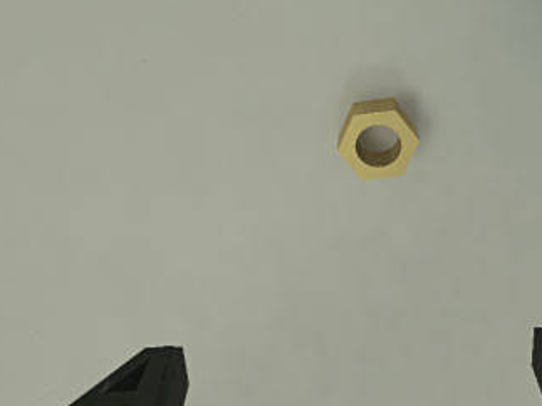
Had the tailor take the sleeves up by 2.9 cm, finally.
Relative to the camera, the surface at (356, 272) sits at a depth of 38.9 cm.
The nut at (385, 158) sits 34.9 cm from the camera.
